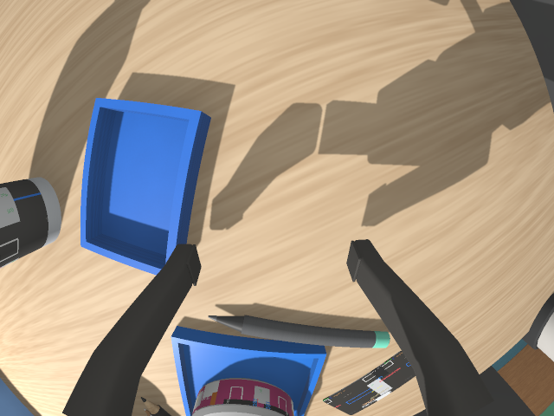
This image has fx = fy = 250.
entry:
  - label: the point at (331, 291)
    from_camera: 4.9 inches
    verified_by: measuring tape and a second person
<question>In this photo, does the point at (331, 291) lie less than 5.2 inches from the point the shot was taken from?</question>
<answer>Yep.</answer>
